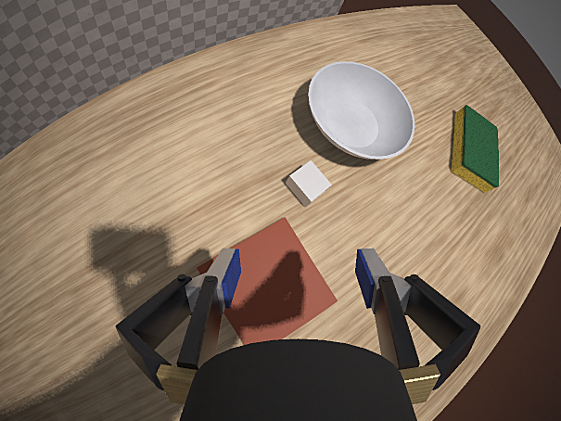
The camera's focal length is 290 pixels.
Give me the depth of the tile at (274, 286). 0.252 m.
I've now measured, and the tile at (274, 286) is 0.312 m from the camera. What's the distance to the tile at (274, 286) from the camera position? 0.312 m.
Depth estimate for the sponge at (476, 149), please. 0.39 m.
